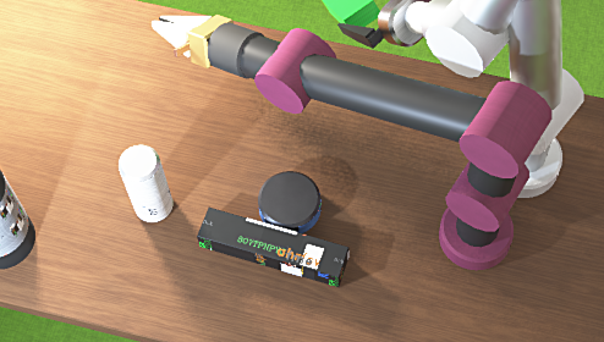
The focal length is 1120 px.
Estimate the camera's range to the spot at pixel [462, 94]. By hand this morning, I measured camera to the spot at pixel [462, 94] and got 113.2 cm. The camera is separated from the spot at pixel [462, 94] by 113.2 cm.
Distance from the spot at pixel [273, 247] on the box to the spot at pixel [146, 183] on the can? The straight-line distance between the spot at pixel [146, 183] on the can and the spot at pixel [273, 247] on the box is 16.8 cm.
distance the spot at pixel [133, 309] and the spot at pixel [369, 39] Measured in 3D, the distance from the spot at pixel [133, 309] to the spot at pixel [369, 39] is 42.2 cm.
